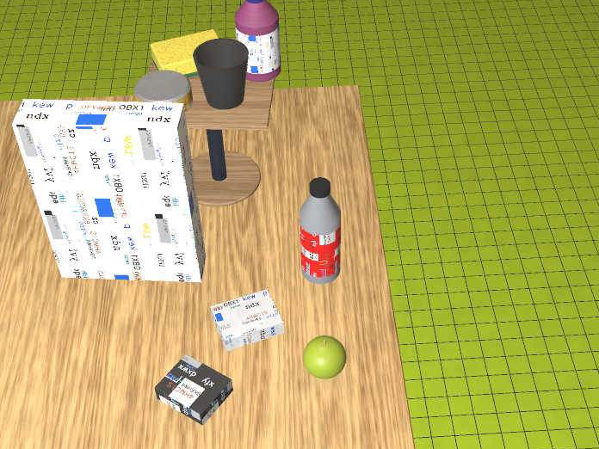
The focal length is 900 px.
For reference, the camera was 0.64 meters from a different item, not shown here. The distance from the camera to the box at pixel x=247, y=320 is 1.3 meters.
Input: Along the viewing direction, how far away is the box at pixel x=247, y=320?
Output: 1.3 meters
